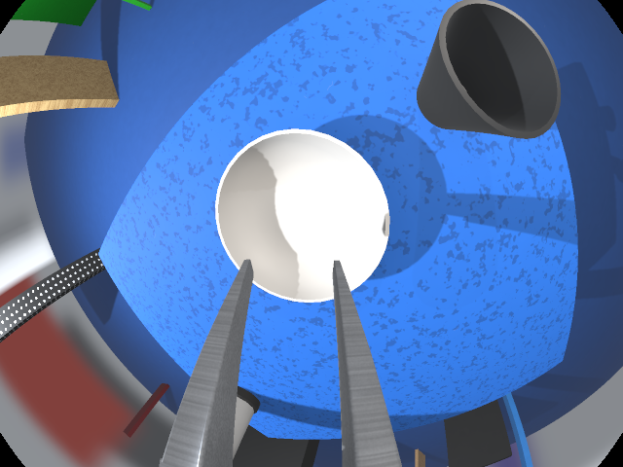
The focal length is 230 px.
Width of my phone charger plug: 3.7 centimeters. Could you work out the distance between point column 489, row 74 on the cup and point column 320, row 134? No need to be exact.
Around 13 centimeters.

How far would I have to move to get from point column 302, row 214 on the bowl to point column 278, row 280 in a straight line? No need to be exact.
That's roughly 6 centimeters.

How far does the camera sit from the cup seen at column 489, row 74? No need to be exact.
It's 9 centimeters away.

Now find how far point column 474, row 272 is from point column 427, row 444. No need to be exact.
roughly 276 centimeters

